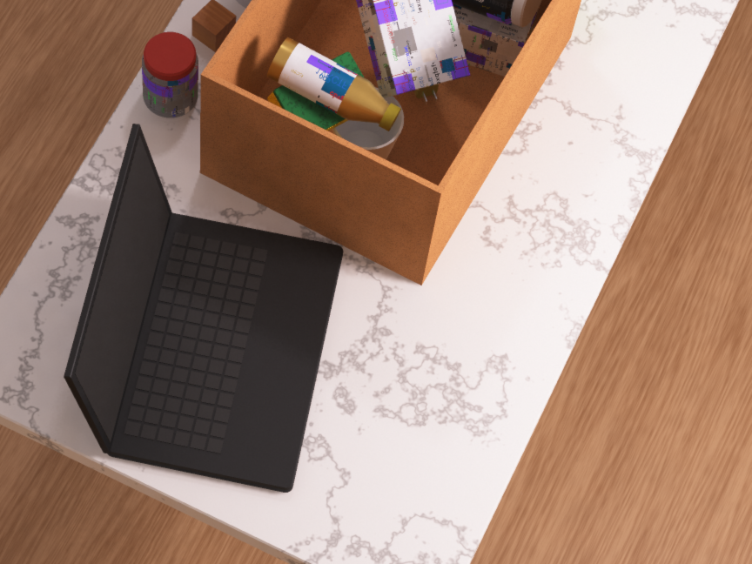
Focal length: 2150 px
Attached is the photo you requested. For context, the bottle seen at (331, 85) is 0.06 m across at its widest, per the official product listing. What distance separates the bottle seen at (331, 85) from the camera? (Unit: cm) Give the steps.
Actual size ≈ 6.0 cm (given)
Edges: (324, 107), (346, 68)
Size in the image = √((346 - 324)² + (107 - 68)²) = 45 px
Depth = focal length · actual size / size in the image = 2150 · 6.0 / 45 = 286.7 cm
